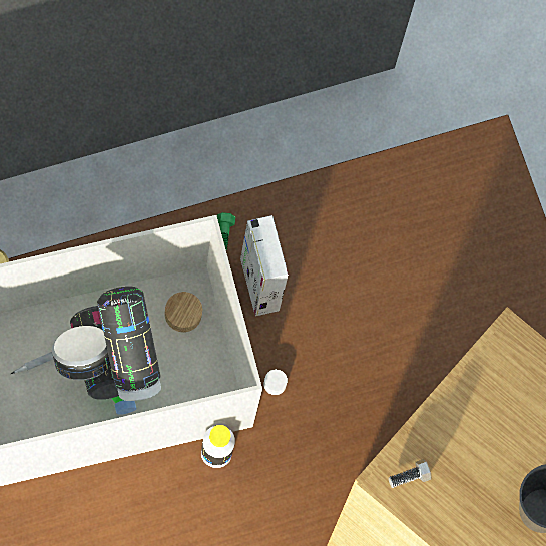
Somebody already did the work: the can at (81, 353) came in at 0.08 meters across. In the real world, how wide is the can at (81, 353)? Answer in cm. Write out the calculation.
Actual size ≈ 8.0 cm (from the question)
Answer: 8.0 cm
